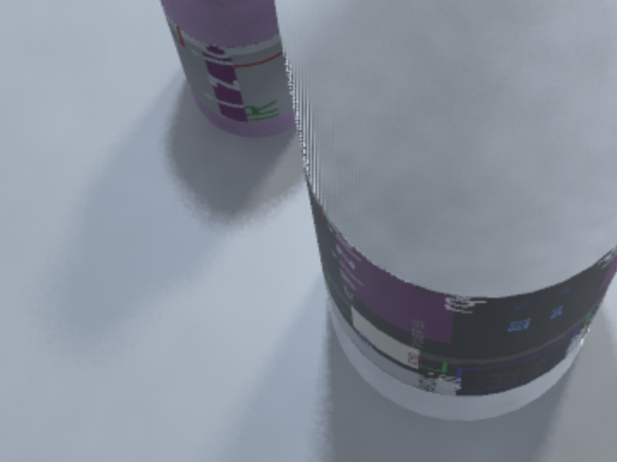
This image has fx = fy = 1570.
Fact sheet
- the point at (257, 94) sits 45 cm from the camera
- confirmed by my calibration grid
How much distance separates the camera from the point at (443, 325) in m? around 0.348 m
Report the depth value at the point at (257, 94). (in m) 0.45 m
